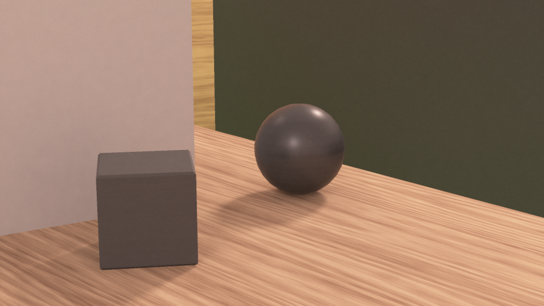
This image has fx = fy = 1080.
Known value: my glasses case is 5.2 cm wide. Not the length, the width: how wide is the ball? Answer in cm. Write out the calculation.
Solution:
Distance ~ 58.0 cm
Edge pixels: (254, 149), (344, 149)
Apparent size = 344 - 254 = 90 px
Physical size = distance * apparent size / focal length = 58.0 * 90 / 1080 = 4.8 cm
